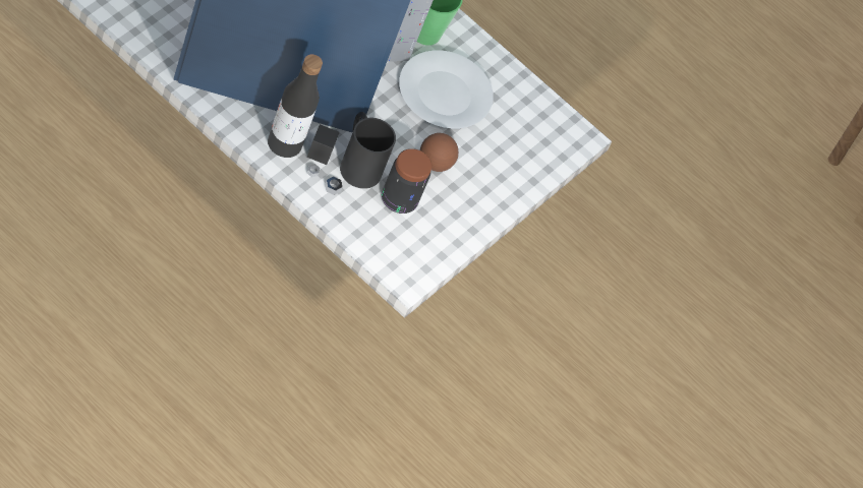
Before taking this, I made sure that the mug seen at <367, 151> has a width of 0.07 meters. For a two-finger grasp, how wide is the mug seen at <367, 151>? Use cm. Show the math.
True size: about 7.0 cm (given)
Answer: 7.0 cm
